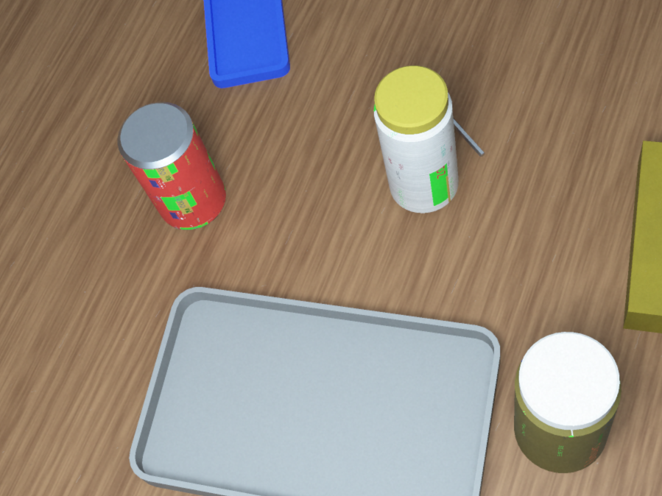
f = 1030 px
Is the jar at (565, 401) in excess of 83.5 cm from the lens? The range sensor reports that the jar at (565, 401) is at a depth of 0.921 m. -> Yes
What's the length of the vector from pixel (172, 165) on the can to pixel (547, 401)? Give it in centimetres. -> 47.4 cm
